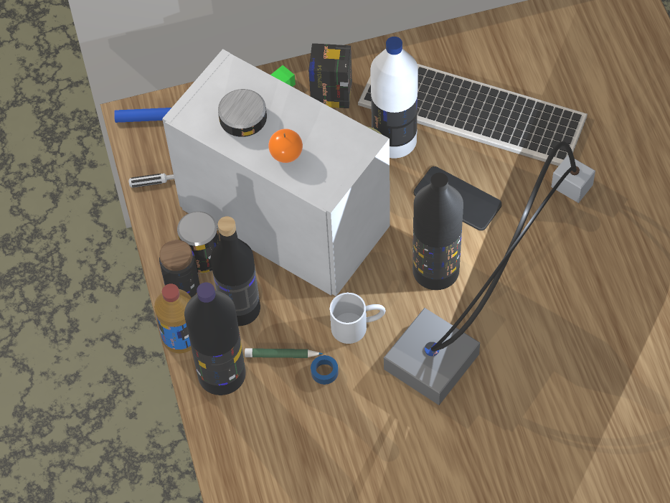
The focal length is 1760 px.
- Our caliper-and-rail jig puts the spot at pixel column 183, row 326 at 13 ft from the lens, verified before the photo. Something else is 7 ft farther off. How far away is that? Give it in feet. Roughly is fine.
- Going by the figure you gave, it's 20 ft.
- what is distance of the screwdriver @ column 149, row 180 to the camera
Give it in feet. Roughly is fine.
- The distance from the camera to the screwdriver @ column 149, row 180 is 14 ft.
